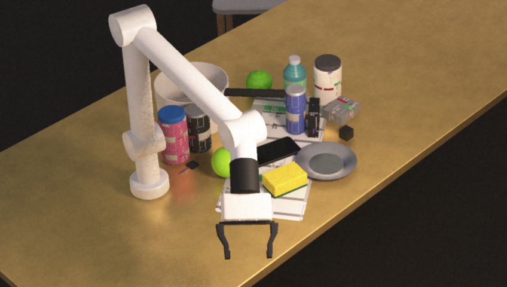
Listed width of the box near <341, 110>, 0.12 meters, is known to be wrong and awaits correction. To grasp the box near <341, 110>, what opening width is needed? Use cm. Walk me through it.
Depth: about 257.1 cm
Opposite edges: (328, 120), (353, 101)
Apparent span = sqrt((353 - 328)^2 + (120 - 101)^2) = 31 px
Focal length: about 950 px
True span = depth * apparent span / focal length = 257.1 * 31 / 950 = 8.4 cm
